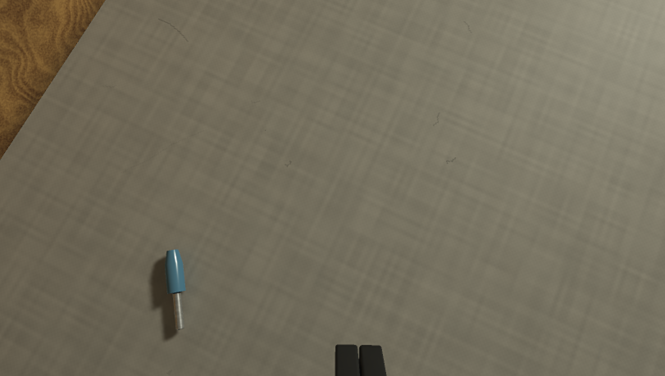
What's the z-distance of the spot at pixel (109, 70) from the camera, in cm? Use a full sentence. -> The camera is separated from the spot at pixel (109, 70) by 22.4 cm.
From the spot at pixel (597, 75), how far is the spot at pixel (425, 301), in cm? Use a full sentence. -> Taking depth into account, the spot at pixel (597, 75) and the spot at pixel (425, 301) are 16 cm apart.
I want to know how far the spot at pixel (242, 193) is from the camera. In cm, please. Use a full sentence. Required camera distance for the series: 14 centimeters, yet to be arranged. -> Seen from the camera, the spot at pixel (242, 193) lies at a depth of 20.9 cm.
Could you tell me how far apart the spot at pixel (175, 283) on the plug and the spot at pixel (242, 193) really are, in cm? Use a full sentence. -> The straight-line distance between the spot at pixel (175, 283) on the plug and the spot at pixel (242, 193) is 5.6 cm.
